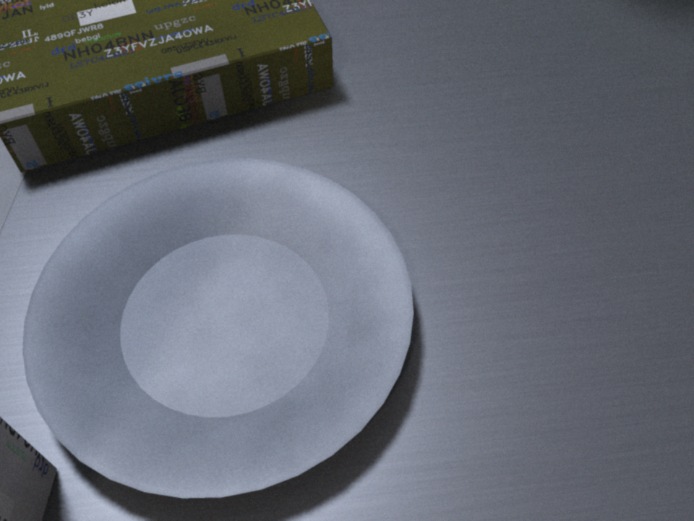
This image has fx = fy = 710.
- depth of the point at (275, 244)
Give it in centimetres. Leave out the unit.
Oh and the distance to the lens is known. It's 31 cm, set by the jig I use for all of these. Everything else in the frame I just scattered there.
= 31
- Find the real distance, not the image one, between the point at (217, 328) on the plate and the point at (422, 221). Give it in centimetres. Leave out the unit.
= 10.3
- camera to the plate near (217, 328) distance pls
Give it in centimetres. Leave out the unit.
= 28.7
